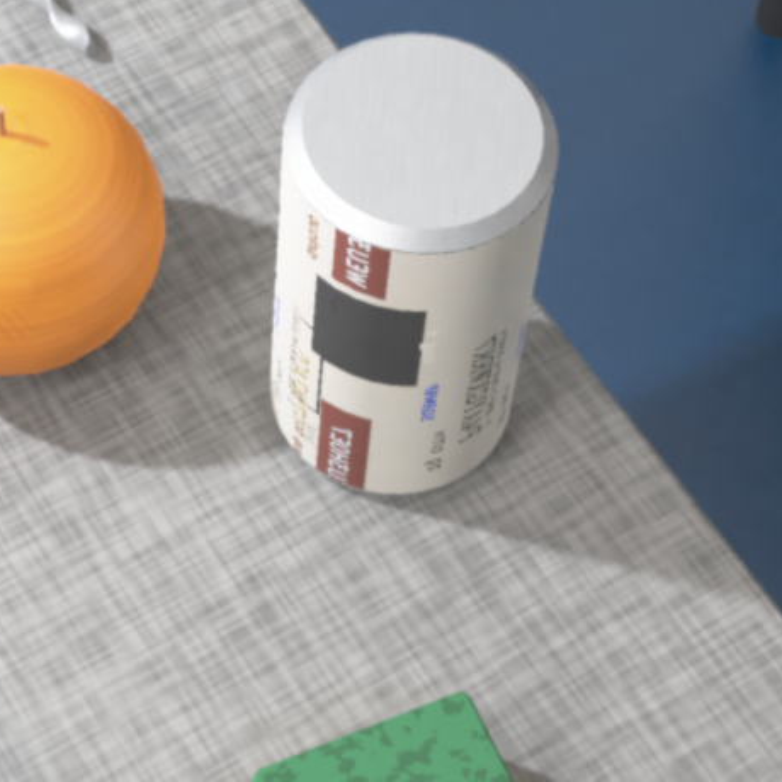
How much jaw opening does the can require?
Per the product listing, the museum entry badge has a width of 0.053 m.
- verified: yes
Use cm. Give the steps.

Distance from the camera ≈ 66.3 cm
Endpoints: (277, 257), (536, 271)
Span in pixels = √((536 - 277)² + (271 - 257)²) = 259 px
Focal length ≈ 2700 px
Actual span = distance from the camera × span in pixels / focal length = 66.3 × 259 / 2700 = 6.4 cm
